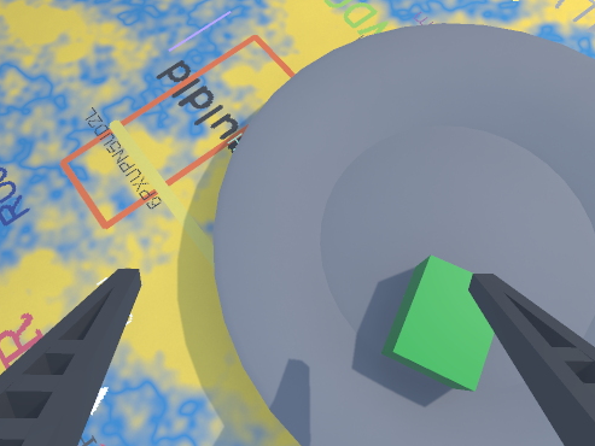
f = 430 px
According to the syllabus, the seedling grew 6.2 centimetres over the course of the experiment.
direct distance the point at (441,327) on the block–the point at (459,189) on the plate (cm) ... 6.4
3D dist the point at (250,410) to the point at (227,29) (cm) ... 17.6
